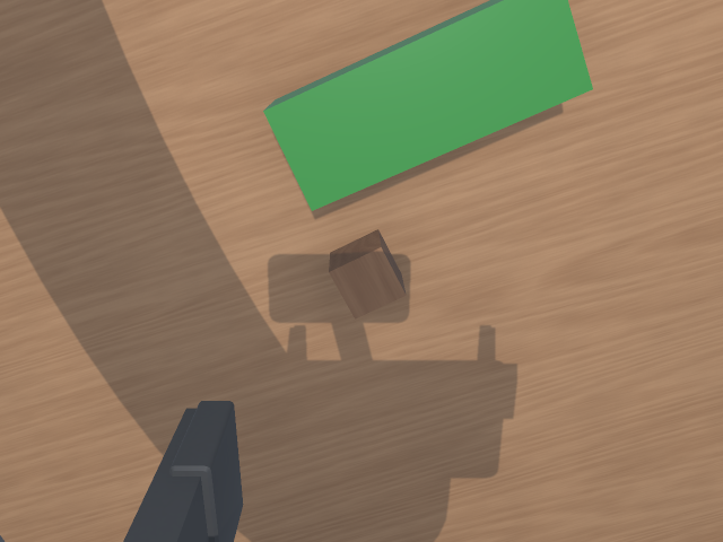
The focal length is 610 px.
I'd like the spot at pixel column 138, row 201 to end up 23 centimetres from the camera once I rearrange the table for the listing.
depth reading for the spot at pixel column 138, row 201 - 36.6 centimetres
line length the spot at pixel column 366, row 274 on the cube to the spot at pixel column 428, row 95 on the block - 10.6 centimetres
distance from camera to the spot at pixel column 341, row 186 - 31.3 centimetres
